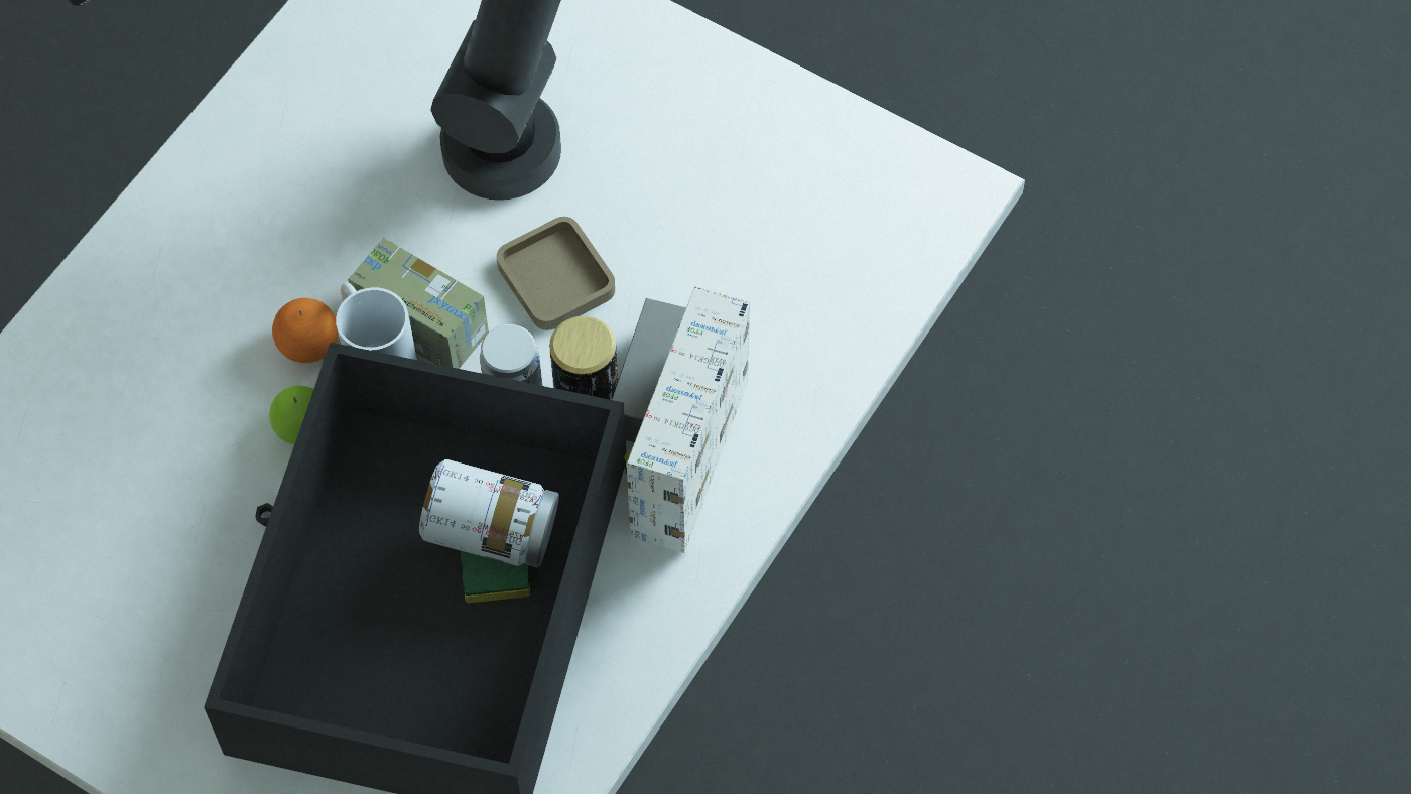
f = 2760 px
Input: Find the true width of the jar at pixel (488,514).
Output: Width-wise, the jar at pixel (488,514) comes in at 8 cm.
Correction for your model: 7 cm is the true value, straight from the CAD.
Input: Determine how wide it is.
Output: Measured across, the jar at pixel (488,514) comes to 7 cm.
